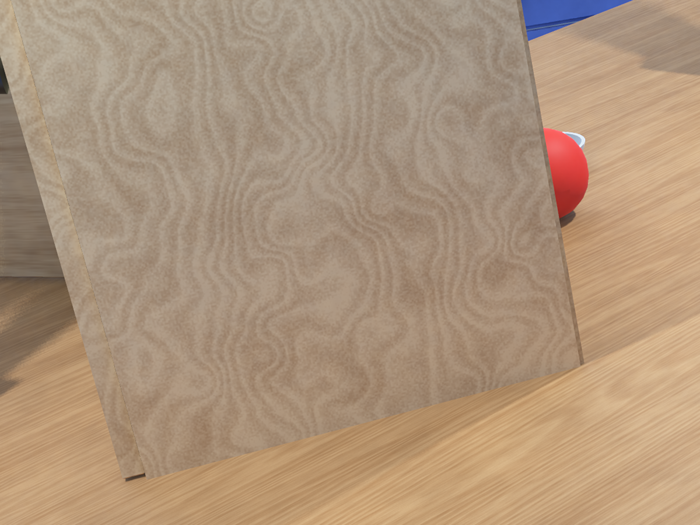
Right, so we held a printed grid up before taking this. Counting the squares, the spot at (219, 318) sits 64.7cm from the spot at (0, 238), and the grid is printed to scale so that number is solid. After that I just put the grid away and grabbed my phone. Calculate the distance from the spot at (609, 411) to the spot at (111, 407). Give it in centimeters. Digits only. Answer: 37.6
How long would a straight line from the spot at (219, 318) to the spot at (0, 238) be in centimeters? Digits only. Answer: 64.7
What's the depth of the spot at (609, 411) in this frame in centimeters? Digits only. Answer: 116.6
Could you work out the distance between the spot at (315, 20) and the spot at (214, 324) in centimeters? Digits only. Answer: 24.1
